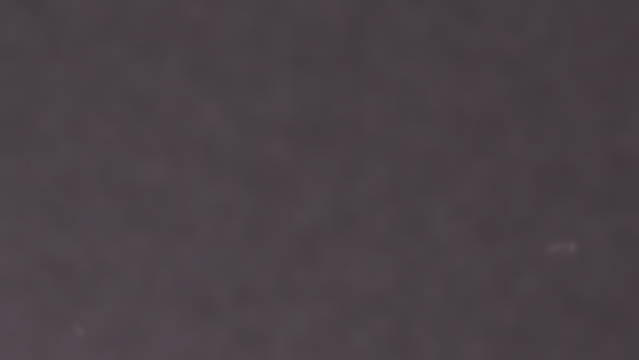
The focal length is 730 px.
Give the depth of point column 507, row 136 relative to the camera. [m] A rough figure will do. 0.07 m
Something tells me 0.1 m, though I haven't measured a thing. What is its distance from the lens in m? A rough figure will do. 0.07 m
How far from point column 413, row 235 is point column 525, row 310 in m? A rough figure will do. 0.02 m
